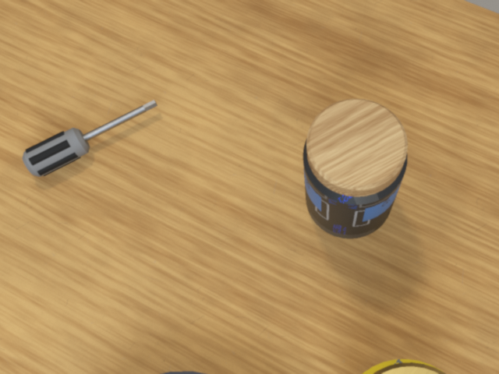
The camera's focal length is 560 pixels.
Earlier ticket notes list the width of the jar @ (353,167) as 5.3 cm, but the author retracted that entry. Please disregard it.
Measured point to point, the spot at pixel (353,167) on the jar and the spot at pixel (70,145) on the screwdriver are 22.6 cm apart.
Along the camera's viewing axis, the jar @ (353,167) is 31.9 cm out.
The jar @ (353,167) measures 6.1 cm across.
